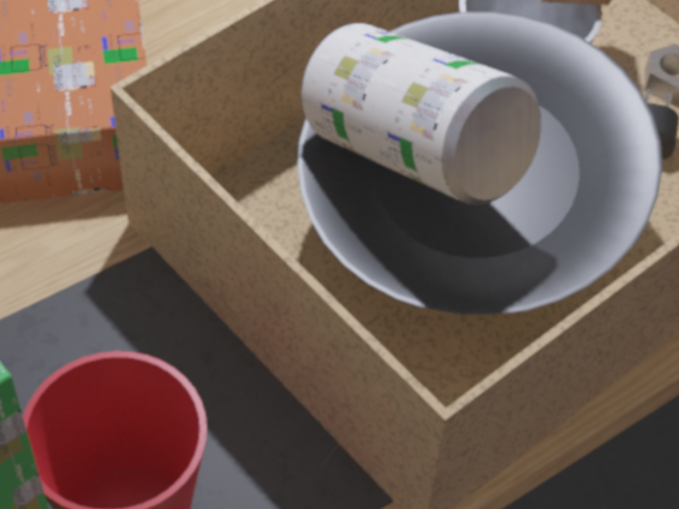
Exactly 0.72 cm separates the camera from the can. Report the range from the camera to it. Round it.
It looks closer to 0.72 m, so I'd double-check that 0.72 cm.
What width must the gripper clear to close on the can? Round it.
That'd be about 0.06 m.
